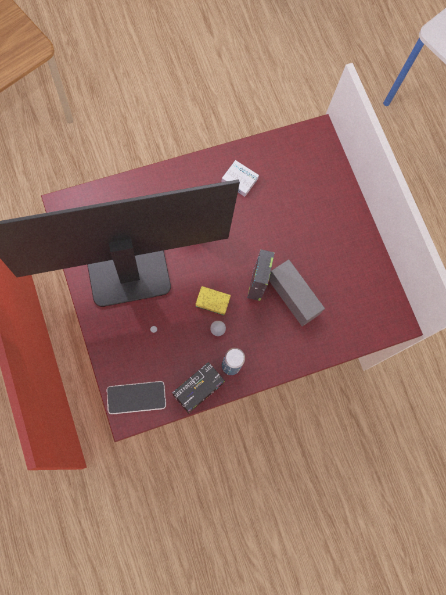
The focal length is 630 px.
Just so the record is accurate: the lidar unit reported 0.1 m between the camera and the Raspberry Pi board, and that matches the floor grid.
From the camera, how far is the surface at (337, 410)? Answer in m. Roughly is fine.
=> around 2.4 m
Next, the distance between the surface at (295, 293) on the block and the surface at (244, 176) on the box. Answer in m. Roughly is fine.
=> around 0.4 m
